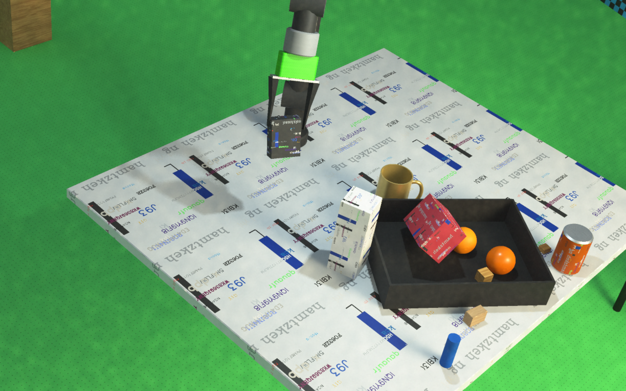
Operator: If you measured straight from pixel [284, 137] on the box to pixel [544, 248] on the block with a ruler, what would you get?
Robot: 0.73 m
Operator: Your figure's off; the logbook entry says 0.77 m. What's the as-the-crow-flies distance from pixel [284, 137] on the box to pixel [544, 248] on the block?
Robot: 0.77 m
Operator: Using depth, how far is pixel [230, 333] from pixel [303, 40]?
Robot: 0.69 m
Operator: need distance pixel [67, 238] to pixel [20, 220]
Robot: 0.19 m
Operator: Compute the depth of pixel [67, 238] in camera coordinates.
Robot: 3.34 m
